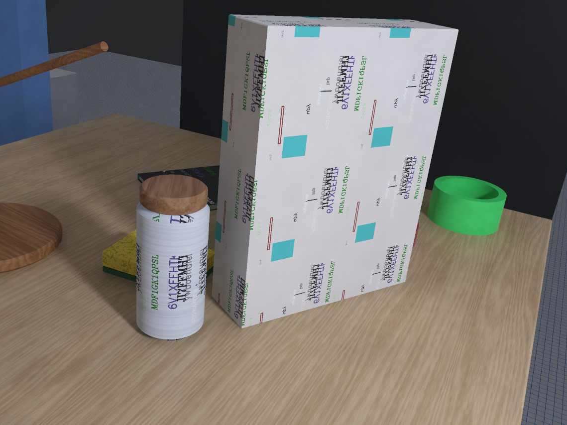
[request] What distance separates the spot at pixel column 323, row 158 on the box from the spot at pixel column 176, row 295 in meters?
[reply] That's roughly 0.173 m.
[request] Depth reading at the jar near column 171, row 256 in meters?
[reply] Maybe 0.482 m.
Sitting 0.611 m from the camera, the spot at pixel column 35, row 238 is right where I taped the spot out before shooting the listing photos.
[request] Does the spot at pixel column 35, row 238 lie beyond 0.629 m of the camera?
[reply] No.
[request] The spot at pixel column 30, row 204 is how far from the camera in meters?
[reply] Depth: 0.713 m.
